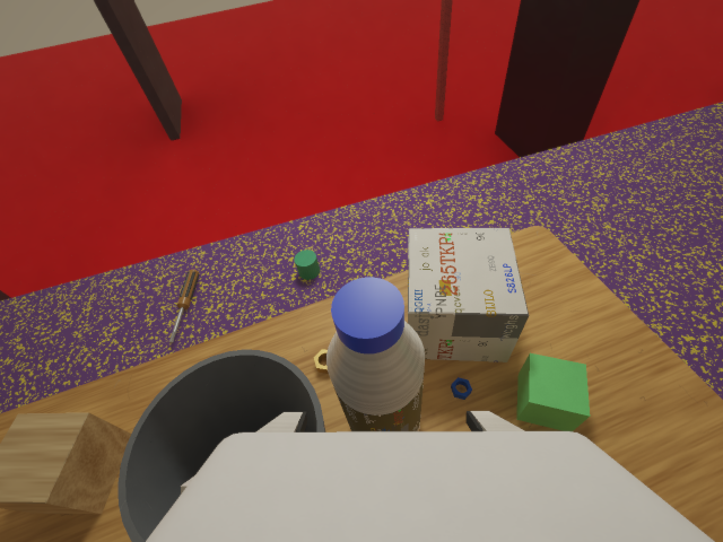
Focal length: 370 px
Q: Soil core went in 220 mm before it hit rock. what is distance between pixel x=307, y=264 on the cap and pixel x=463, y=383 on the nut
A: around 167 mm
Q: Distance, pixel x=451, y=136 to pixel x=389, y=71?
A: around 870 mm
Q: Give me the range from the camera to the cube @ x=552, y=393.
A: around 231 mm
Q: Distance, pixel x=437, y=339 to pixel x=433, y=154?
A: around 1692 mm
